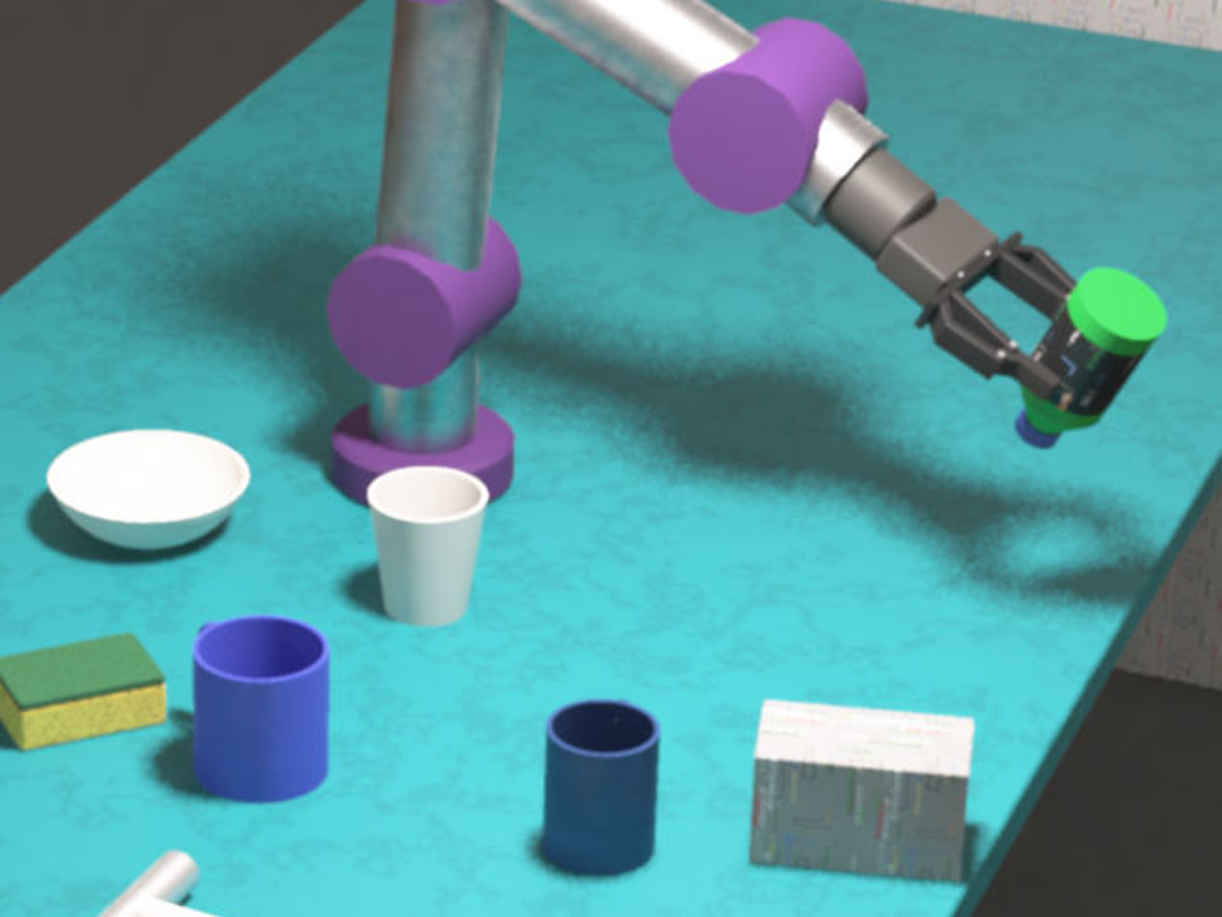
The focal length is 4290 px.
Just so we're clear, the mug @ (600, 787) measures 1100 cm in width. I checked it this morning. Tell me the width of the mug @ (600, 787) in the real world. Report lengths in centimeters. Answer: About 7 cm, going by the photo. Is 1100 cm a typo?
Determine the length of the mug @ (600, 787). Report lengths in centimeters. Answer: 11 cm
